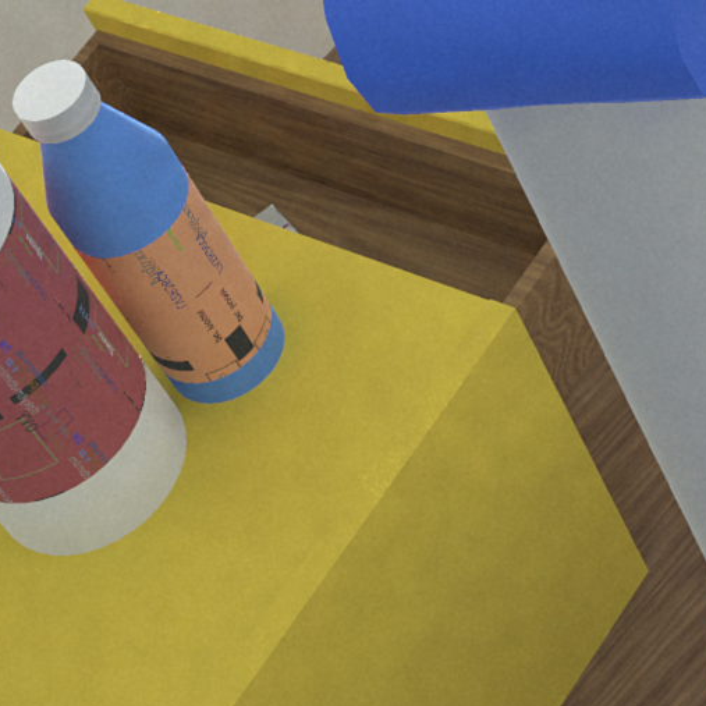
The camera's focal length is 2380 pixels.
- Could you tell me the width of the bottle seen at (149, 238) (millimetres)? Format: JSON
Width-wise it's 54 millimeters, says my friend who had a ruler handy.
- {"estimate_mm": 54}
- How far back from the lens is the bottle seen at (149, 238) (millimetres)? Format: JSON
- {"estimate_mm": 958}
